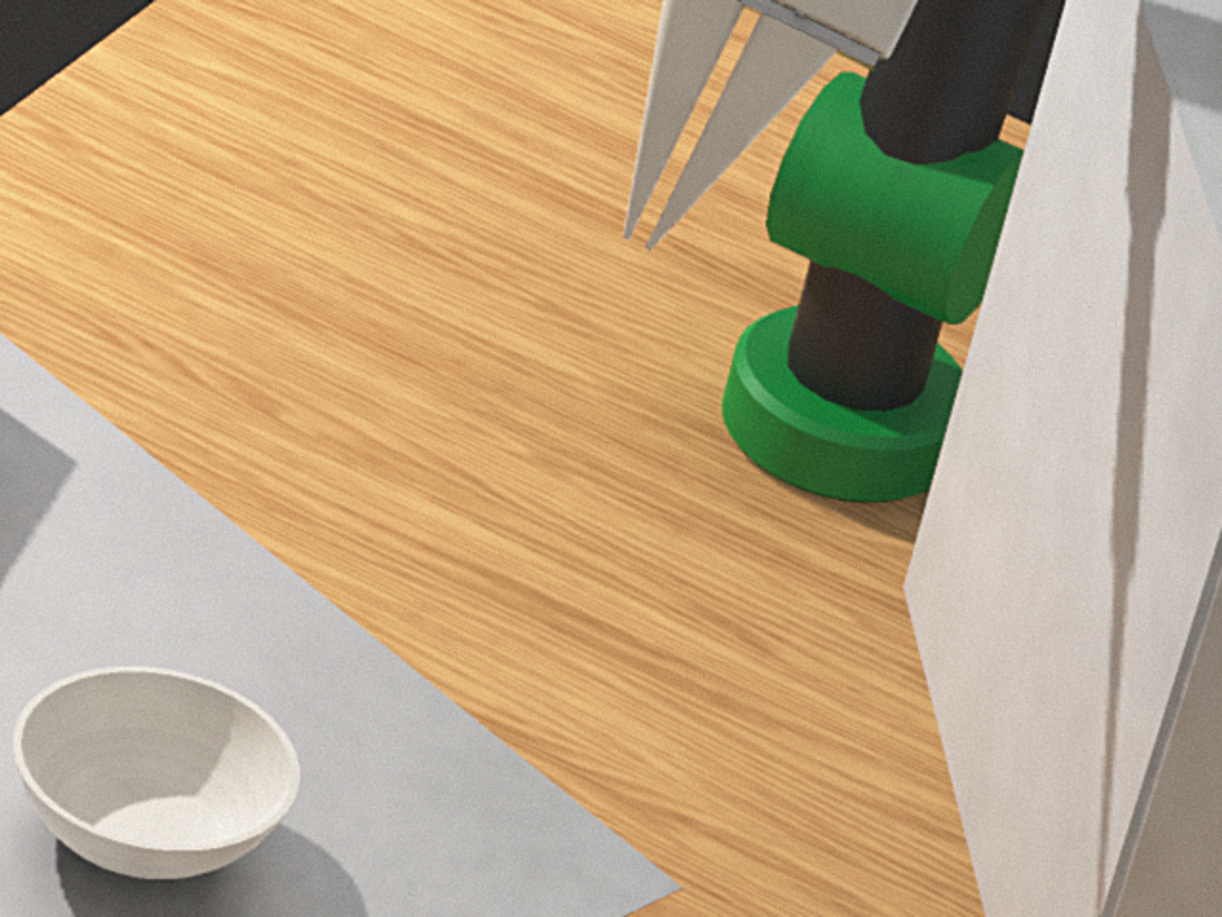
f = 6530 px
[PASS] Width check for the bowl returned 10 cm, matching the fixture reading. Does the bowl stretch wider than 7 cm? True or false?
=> true
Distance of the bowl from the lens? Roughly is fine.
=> It's 239 cm away.
